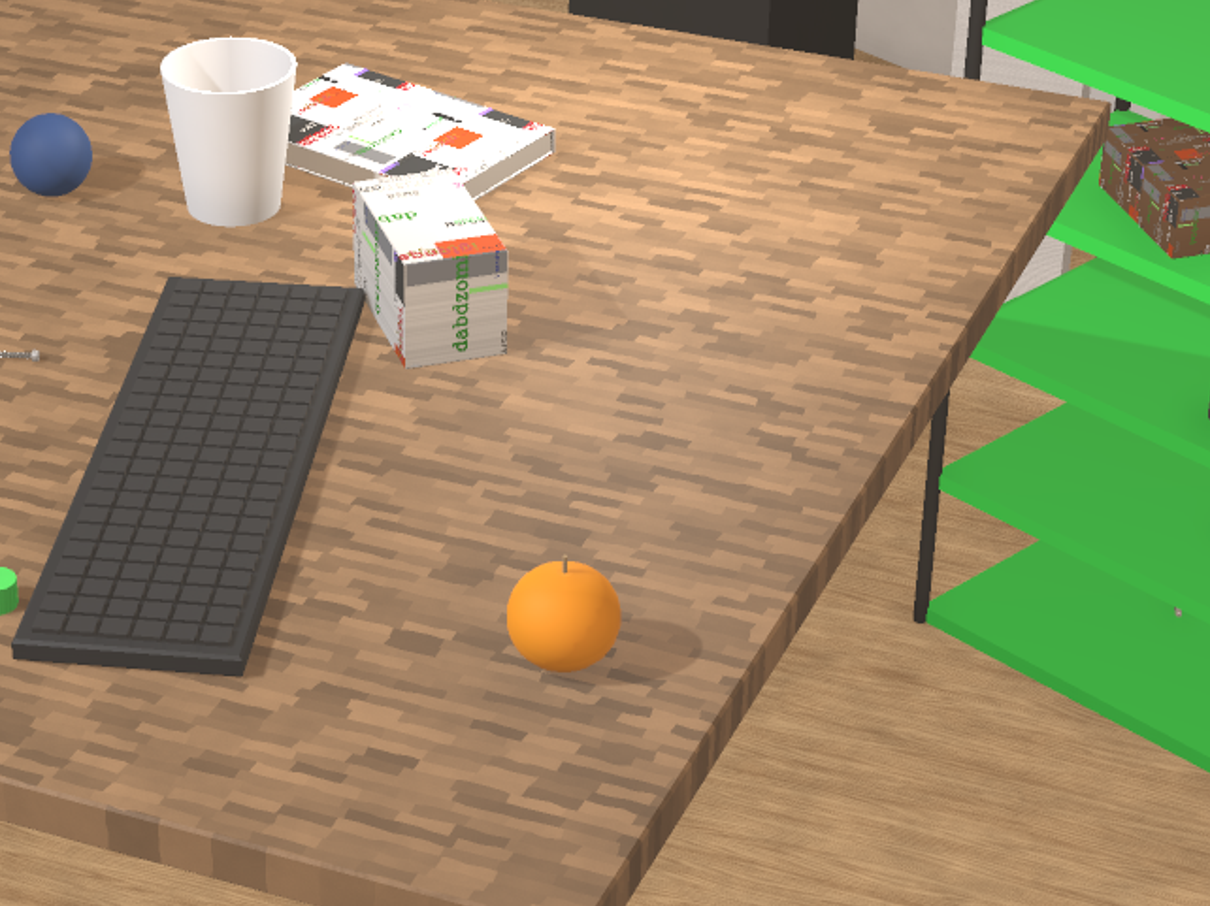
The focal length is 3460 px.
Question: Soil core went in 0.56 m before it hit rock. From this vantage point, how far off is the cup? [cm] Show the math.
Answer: Physical span ≈ 7.5 cm
Edge pixels: (174, 131), (287, 131)
Span in the image = 287 - 174 = 113 px
Distance = focal length × physical span / span in the image = 3460 × 7.5 / 113 = 229.6 cm
